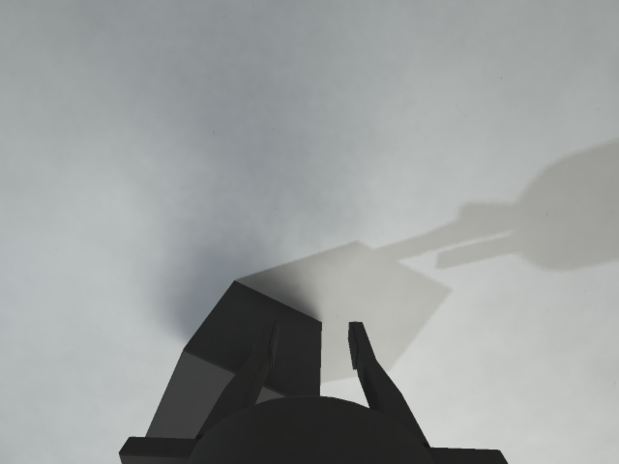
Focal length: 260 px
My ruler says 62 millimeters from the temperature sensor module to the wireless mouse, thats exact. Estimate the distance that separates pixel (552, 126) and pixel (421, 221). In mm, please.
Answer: 101 millimeters.
